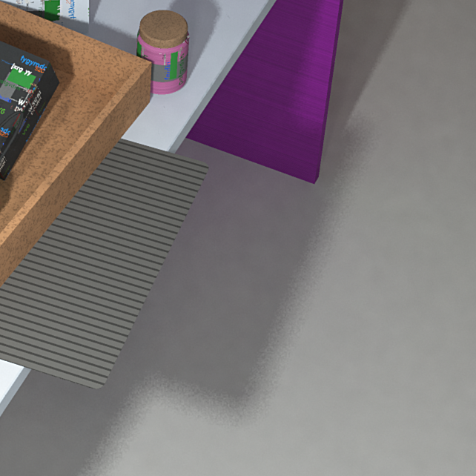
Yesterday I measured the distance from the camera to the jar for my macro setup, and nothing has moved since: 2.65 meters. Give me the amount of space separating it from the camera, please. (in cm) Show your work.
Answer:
Depth = 265.0 cm (your figure)
Answer: 265.0 cm
